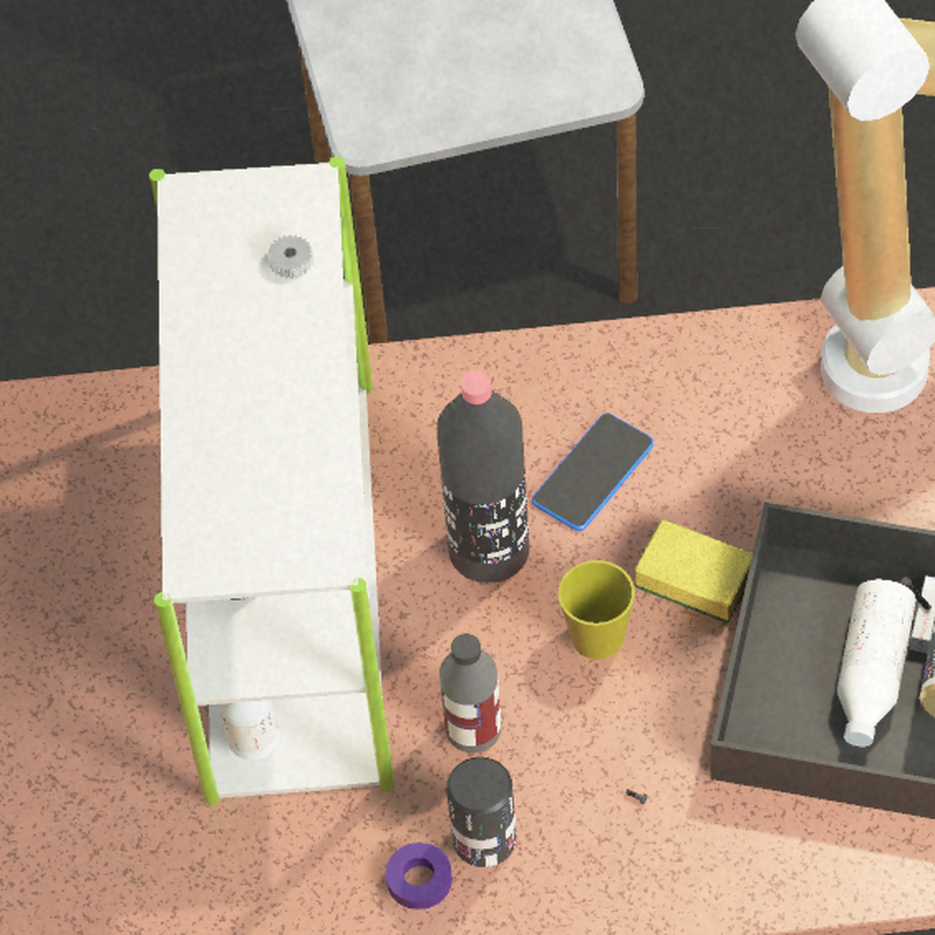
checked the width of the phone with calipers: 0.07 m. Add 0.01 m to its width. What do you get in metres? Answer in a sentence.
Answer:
That would be 0.08 m.
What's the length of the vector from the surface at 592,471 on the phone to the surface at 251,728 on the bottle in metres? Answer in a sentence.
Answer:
It comes to 0.51 m.
